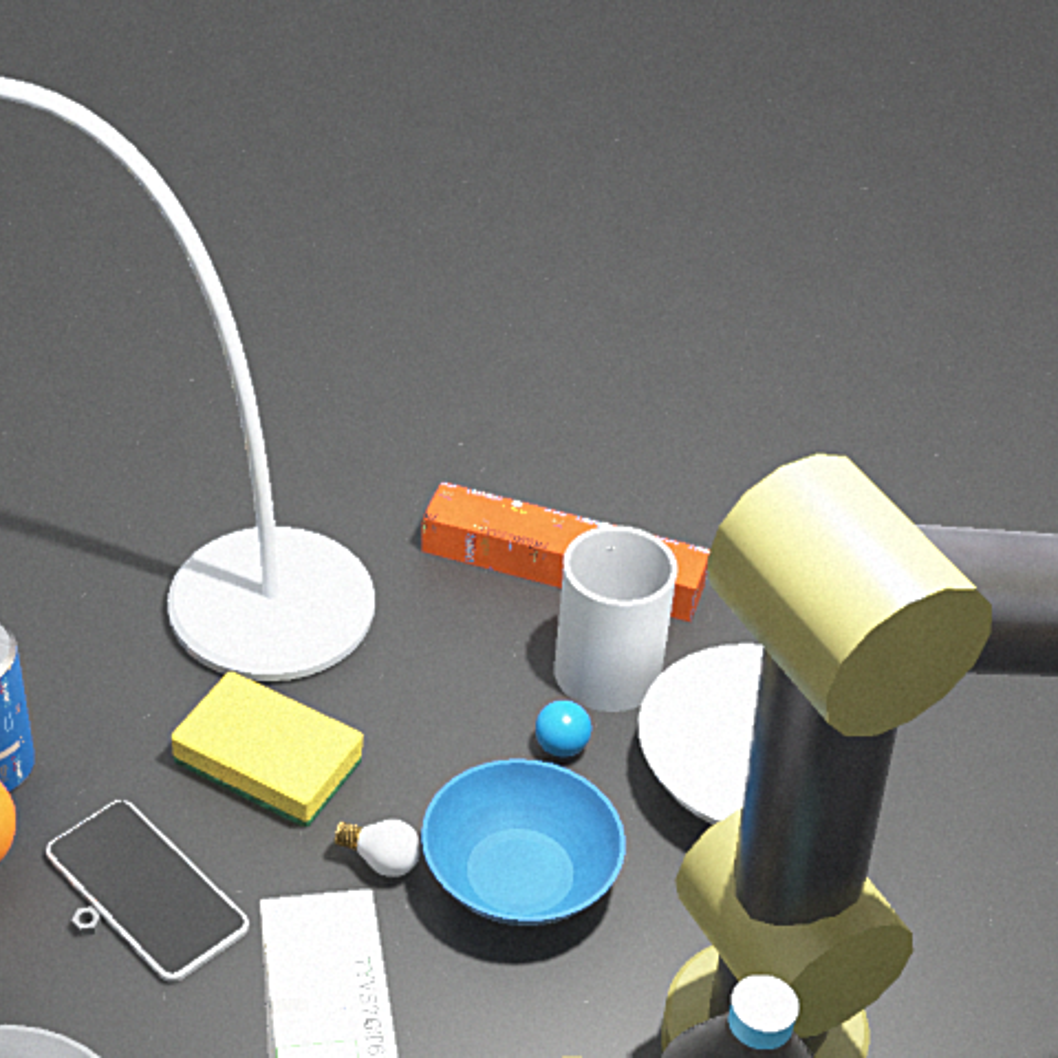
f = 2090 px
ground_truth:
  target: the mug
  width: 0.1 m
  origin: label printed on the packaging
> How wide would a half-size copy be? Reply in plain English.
That comes to 0.05 m.
